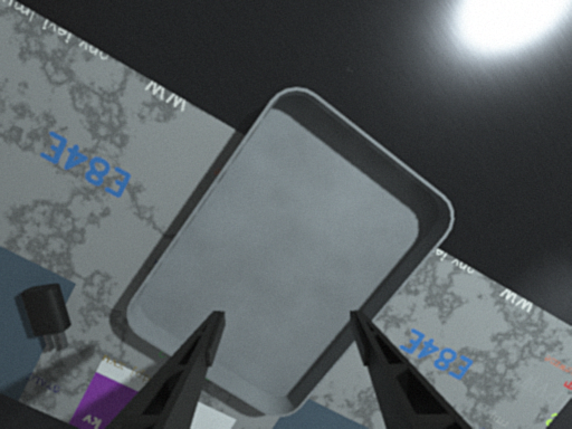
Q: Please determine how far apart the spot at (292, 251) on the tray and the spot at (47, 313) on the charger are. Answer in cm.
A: about 21.2 cm
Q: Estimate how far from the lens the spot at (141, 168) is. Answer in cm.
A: about 28.3 cm
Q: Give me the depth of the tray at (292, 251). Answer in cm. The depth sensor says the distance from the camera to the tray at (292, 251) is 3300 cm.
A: About 29.7 cm, going by the photo. Is 3300 cm a typo?
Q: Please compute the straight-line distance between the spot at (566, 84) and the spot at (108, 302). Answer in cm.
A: about 42.4 cm
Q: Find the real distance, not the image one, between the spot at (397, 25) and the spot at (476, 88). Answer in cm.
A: about 8.1 cm
